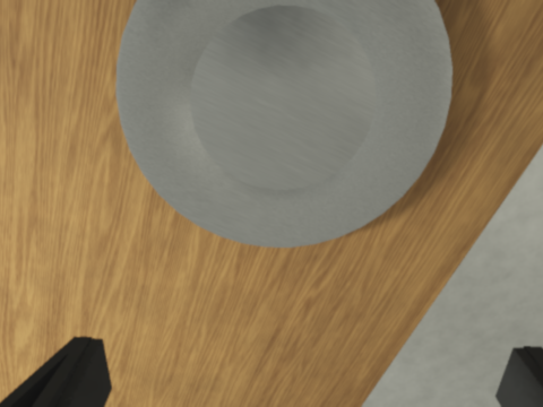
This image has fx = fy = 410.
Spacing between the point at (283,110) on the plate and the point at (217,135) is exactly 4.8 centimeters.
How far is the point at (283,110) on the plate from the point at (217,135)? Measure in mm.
48
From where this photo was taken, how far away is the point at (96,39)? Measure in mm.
255
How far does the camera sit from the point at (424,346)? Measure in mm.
1354
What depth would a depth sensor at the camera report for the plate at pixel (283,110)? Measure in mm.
275
